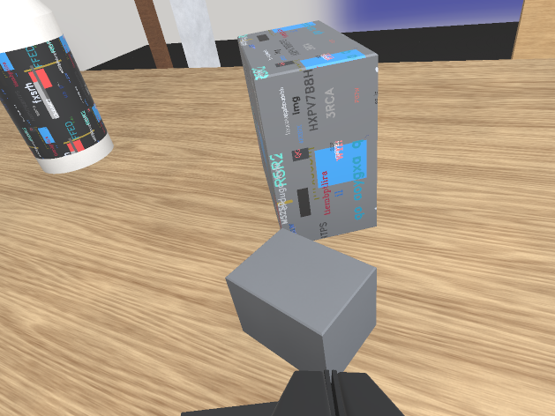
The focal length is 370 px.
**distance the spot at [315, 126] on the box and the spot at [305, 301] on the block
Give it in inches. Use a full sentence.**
Going straight from the spot at [315, 126] on the box to the spot at [305, 301] on the block covers 3.1 inches.

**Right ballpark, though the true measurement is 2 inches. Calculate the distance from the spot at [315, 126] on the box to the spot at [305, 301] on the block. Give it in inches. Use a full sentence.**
The segment joining the spot at [315, 126] on the box and the spot at [305, 301] on the block has a length of 2 inches.

